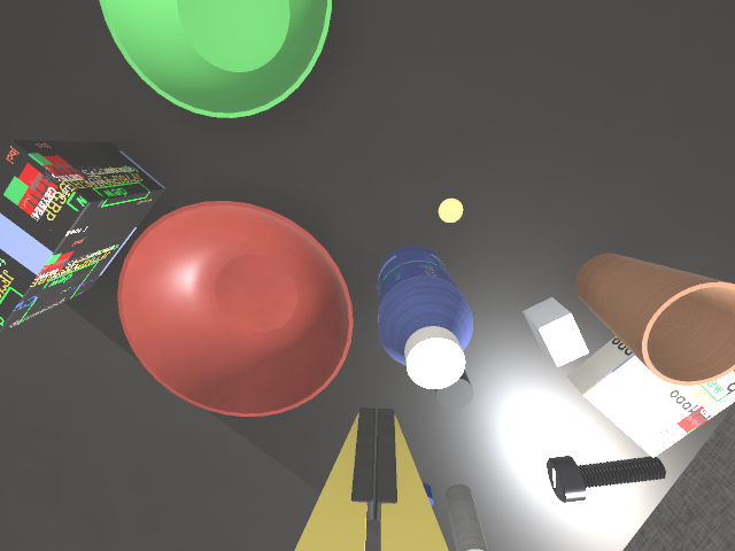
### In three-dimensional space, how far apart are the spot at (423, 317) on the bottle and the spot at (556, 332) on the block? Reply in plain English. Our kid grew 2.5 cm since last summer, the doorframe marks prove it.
Taking depth into account, the spot at (423, 317) on the bottle and the spot at (556, 332) on the block are 15 cm apart.

